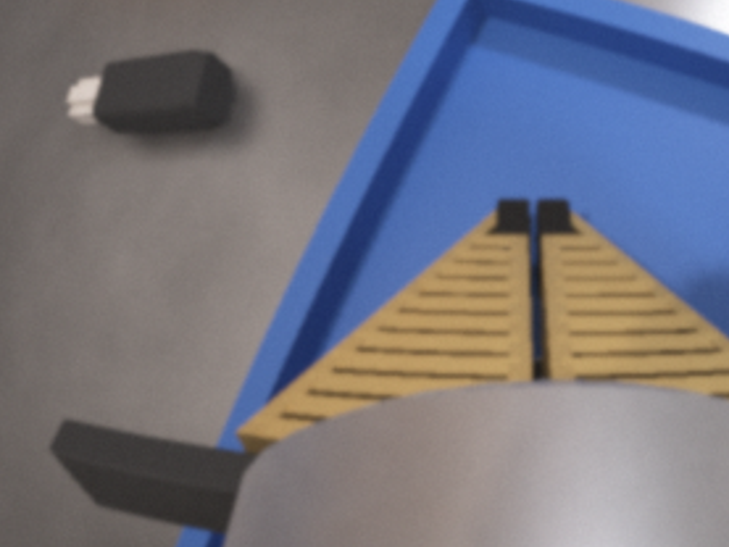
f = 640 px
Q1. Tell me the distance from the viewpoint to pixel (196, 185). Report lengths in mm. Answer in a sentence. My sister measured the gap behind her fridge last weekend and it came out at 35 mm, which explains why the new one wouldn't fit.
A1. Seen from the camera, pixel (196, 185) lies at a depth of 167 mm.

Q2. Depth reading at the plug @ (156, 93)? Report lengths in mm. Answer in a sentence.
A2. The z-distance from the camera to the plug @ (156, 93) is 160 mm.

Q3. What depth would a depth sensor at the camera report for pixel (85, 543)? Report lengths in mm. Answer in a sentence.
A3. The camera sees pixel (85, 543) at a depth of 160 mm.

